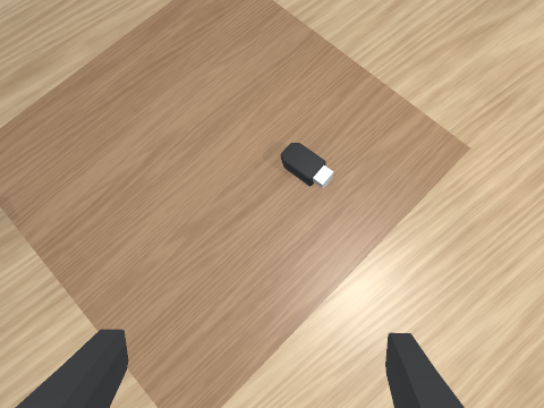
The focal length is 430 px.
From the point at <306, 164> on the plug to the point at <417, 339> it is 14.6 cm.
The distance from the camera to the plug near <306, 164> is 32.6 cm.
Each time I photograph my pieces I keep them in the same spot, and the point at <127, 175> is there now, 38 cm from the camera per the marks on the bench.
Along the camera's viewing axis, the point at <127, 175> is 38 cm out.
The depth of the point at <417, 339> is 31.2 cm.
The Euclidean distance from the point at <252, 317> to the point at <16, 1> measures 41.3 cm.
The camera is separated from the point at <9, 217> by 37.6 cm.
